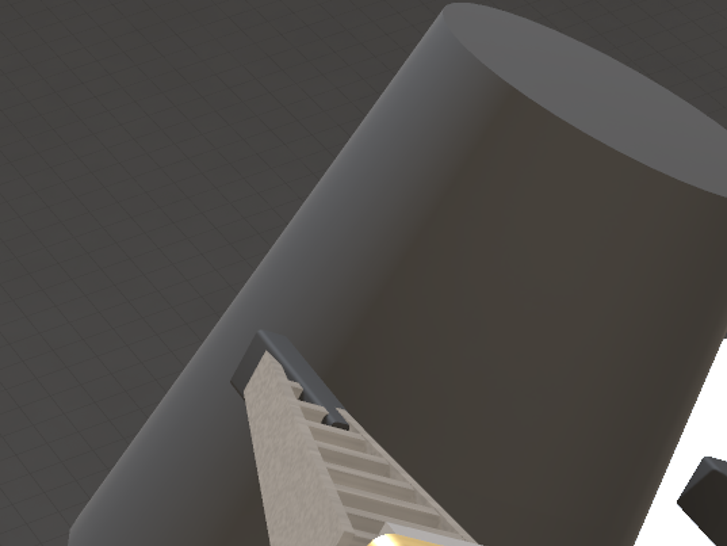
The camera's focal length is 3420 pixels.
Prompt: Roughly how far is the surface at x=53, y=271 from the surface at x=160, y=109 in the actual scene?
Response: 22 centimeters

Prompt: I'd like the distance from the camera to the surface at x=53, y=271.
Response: 248.3 centimeters

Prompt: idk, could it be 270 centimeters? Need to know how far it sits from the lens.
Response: 248.3 centimeters

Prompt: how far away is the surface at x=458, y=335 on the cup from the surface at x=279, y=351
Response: 2.7 centimeters

